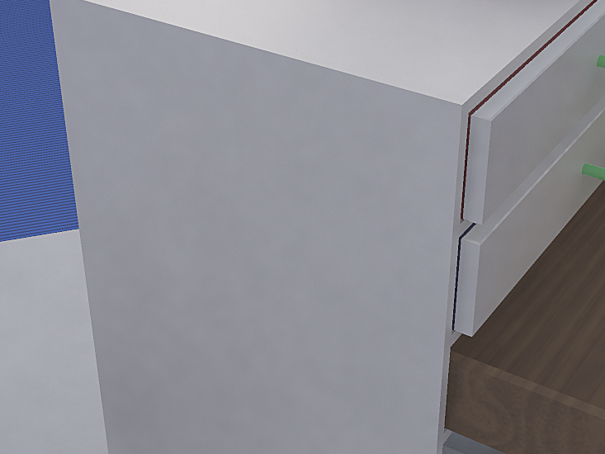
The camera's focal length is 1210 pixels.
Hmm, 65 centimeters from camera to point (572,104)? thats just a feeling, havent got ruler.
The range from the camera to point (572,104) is 76 centimeters.
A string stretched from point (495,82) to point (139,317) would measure 34 centimeters.
